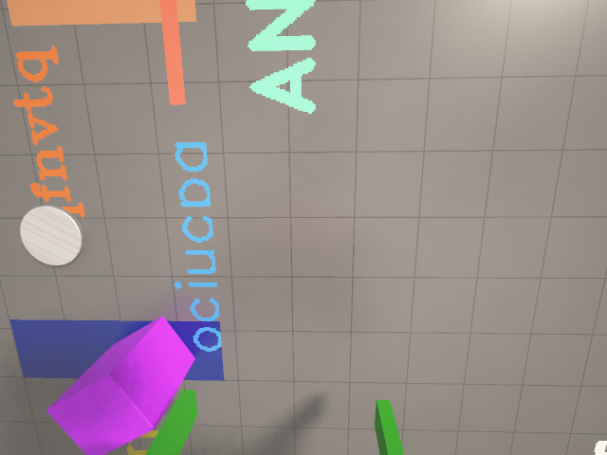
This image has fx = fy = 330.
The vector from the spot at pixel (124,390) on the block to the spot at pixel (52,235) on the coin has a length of 2.4 inches.
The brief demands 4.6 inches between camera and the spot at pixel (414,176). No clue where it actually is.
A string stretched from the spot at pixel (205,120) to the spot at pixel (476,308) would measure 4.5 inches.
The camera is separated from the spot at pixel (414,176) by 4.3 inches.
